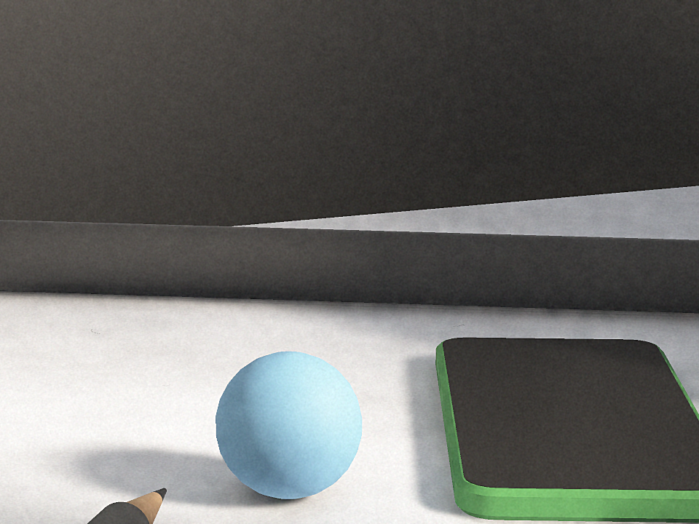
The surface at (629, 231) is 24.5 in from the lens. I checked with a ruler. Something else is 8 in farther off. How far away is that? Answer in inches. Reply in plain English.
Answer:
That would be 32.5 in.
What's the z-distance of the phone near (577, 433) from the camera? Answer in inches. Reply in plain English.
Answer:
Measured from the camera, the phone near (577, 433) is 15.7 in away.
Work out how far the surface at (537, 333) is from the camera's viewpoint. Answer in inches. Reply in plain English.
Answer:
Along the camera's viewing axis, the surface at (537, 333) is 19.7 in out.
